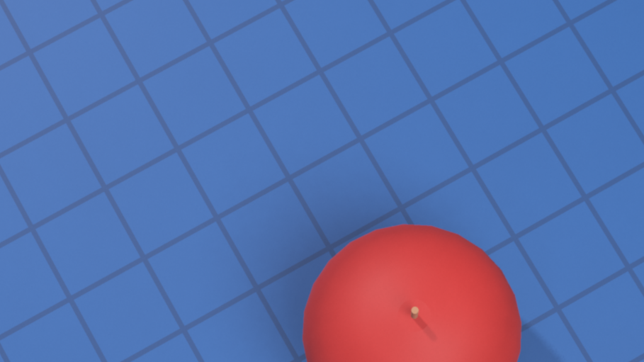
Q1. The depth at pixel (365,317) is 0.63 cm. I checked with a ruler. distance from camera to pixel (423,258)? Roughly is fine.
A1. Around 0.64 m

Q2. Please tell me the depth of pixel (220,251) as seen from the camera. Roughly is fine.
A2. Around 0.71 m

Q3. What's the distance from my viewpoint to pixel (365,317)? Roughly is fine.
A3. It looks closer to 0.63 m, so I'd double-check that 0.63 cm.

